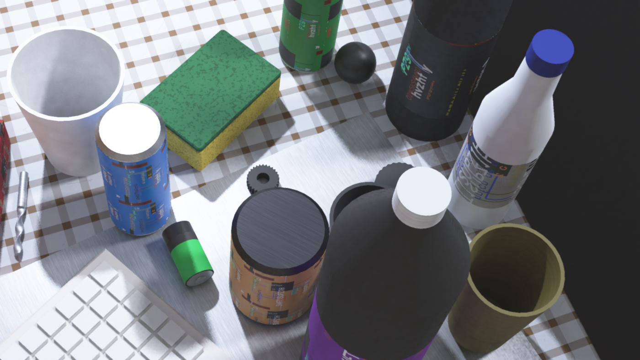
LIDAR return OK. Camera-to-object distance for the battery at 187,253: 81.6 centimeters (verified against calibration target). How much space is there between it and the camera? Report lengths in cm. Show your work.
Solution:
Depth ≈ 81.6 cm (as stated)
Answer: 81.6 cm
